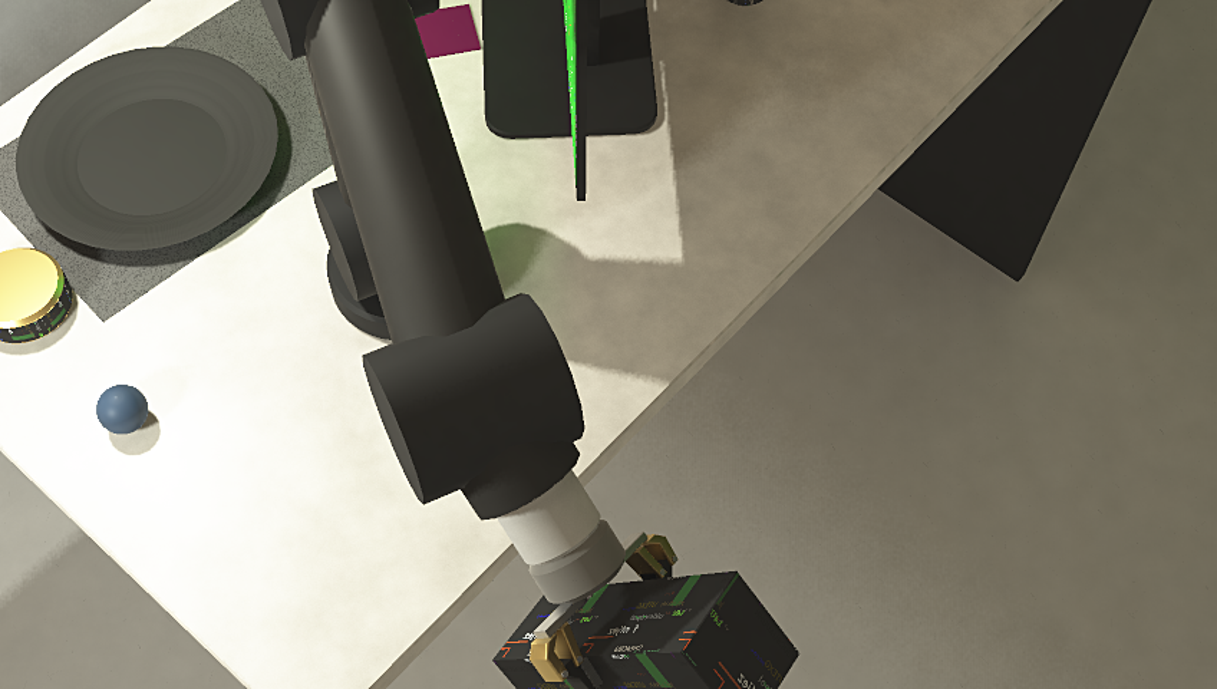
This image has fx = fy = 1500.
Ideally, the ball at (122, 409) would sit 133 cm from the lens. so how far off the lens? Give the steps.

True size ≈ 4.1 cm
Endpoints: (96, 409), (147, 409)
Size in pixels = 147 - 96 = 51 px
Depth = focal length · true size / size in pixels = 1500 · 4.1 / 51 = 120.6 cm
